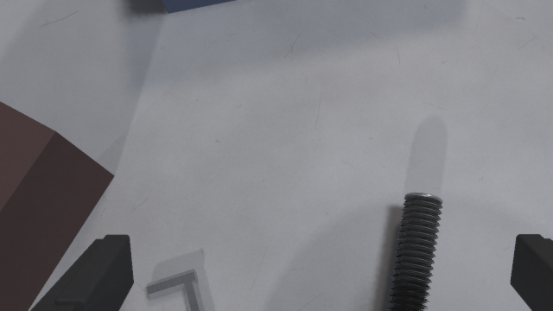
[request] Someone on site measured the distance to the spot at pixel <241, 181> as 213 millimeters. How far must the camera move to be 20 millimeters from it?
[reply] 193 millimeters
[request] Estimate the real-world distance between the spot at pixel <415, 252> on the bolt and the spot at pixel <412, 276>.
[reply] 9 millimeters
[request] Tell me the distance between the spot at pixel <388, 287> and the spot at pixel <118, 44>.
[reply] 158 millimeters
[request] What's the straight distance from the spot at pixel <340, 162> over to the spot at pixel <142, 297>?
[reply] 95 millimeters
